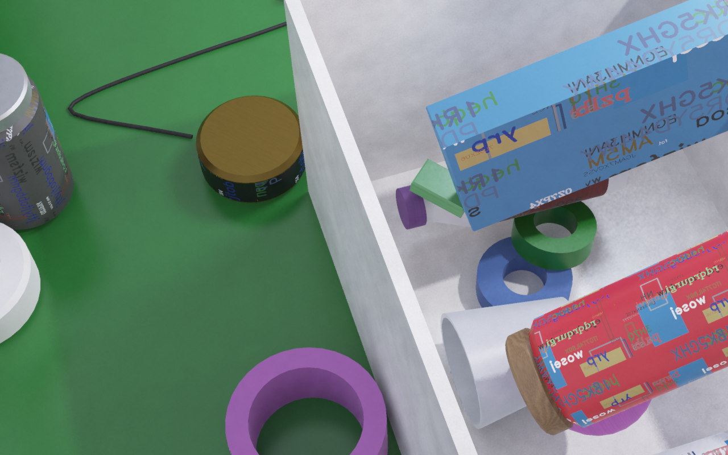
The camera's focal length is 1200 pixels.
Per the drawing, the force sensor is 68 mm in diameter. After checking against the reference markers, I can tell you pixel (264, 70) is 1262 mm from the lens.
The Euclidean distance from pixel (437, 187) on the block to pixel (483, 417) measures 197 mm.
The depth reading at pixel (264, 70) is 1262 mm.
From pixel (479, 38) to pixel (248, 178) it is 258 mm.
